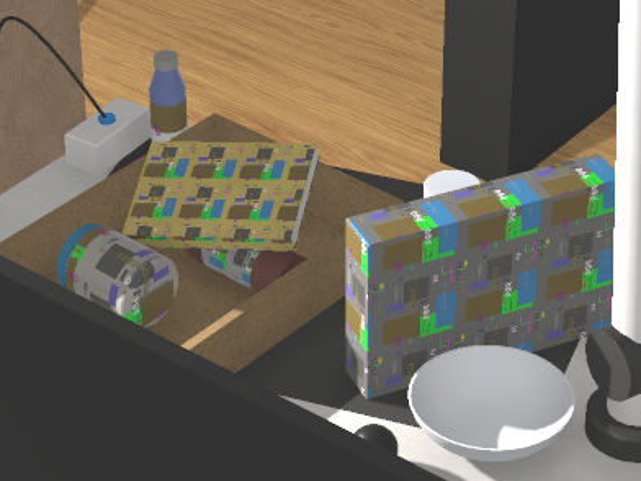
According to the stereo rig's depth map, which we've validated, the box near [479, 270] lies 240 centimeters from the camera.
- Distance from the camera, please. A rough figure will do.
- 240 centimeters
